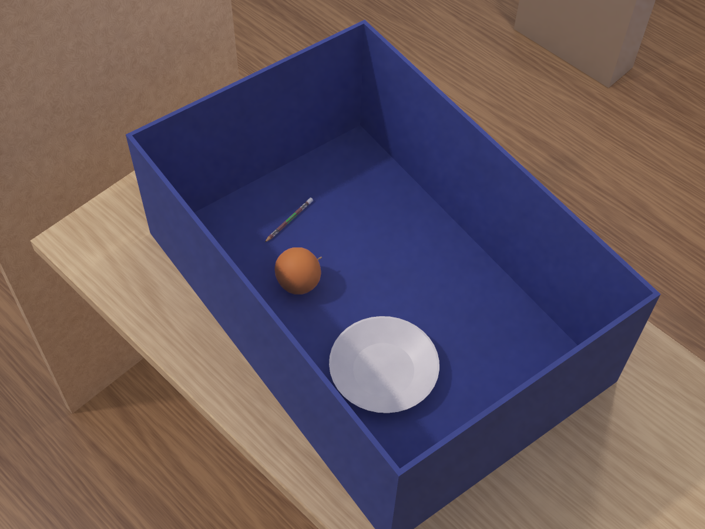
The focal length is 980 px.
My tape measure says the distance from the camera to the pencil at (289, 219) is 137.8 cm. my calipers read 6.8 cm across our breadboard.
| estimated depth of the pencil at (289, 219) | 137.8 cm |
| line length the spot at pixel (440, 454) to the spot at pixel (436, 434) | 21 cm |
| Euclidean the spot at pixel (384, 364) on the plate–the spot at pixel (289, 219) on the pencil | 26.4 cm |
